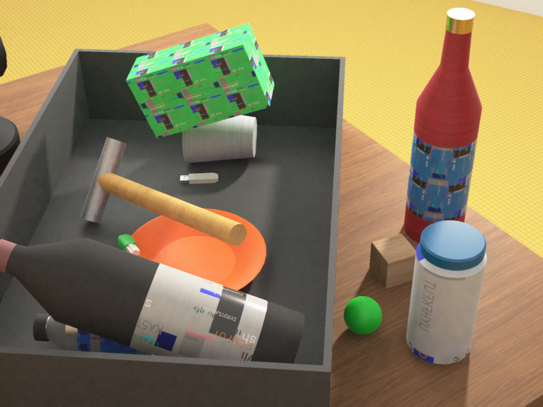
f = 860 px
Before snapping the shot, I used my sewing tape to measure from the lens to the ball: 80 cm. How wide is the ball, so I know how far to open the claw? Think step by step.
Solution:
Distance from the camera = 80.0 cm (as stated)
Edges: (349, 302), (376, 328)
Size in the image = √((376 - 349)² + (328 - 302)²) = 37 px
Actual size = distance from the camera × size in the image / focal length = 80.0 × 37 / 860 = 3.4 cm
